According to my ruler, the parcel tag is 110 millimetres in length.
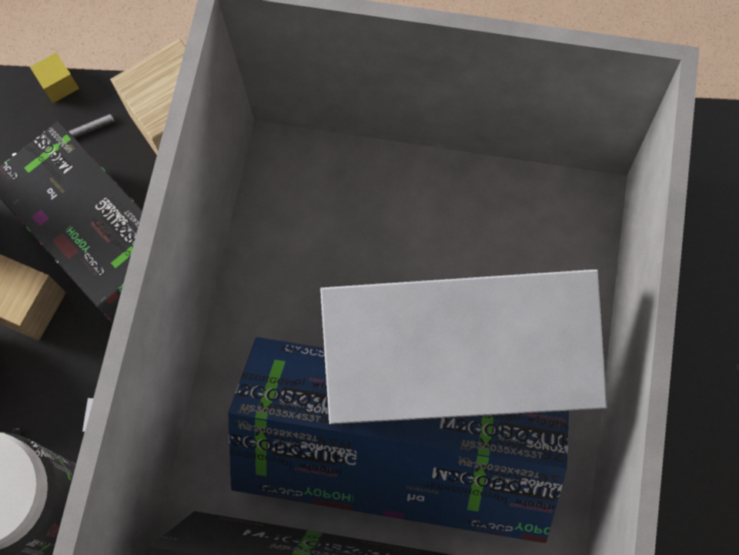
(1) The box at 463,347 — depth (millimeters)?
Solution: 591 mm
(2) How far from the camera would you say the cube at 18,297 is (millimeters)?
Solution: 733 mm
